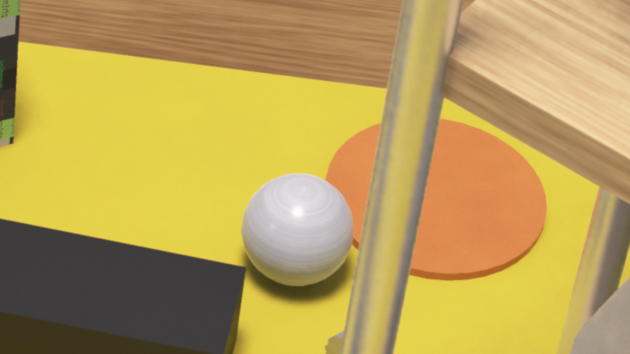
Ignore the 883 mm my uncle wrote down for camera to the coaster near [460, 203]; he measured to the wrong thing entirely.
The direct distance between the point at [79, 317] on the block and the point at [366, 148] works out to 180 mm.
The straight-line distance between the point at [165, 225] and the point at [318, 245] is 73 mm.
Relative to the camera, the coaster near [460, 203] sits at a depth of 1081 mm.
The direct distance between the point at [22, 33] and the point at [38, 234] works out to 1187 mm.
